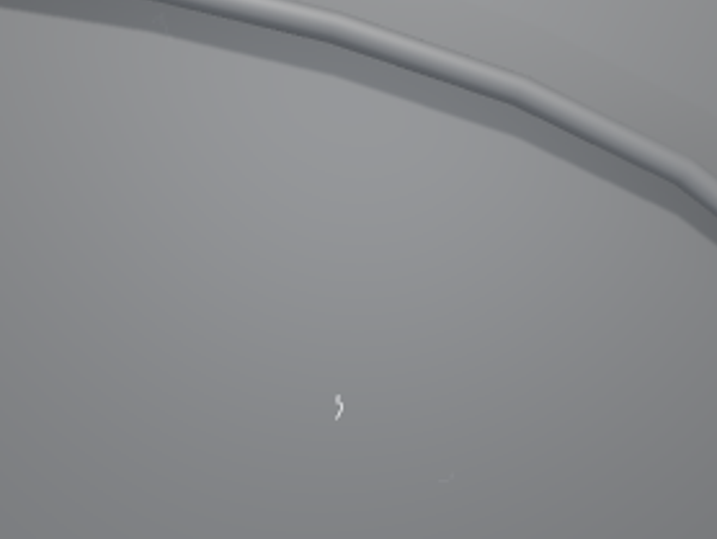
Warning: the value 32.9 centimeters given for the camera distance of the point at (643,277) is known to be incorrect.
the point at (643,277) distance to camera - 23.9 centimeters
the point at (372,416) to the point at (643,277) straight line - 5.6 centimeters
